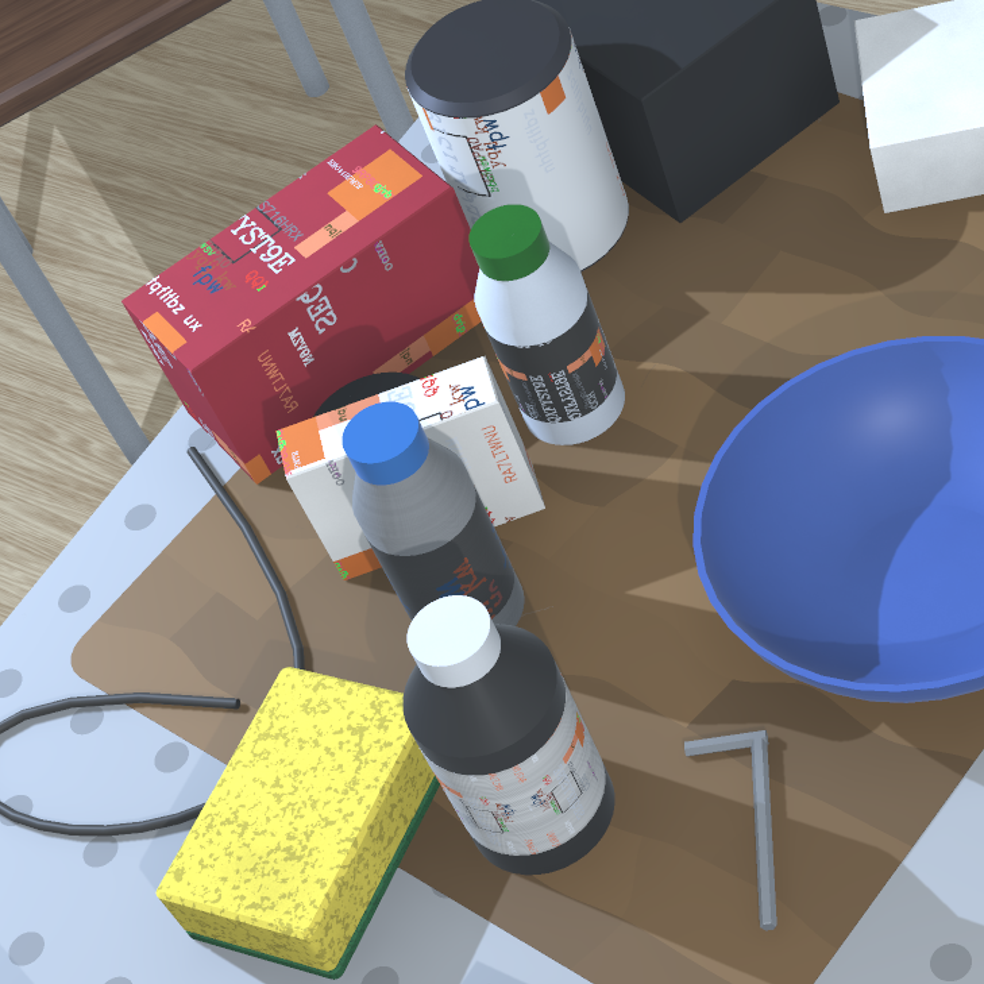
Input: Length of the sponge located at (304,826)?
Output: Estimated 4.4 in.
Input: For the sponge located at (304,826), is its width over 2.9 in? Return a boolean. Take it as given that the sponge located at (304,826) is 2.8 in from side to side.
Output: false
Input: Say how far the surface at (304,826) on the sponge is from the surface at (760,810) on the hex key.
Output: I get 6.3 in.
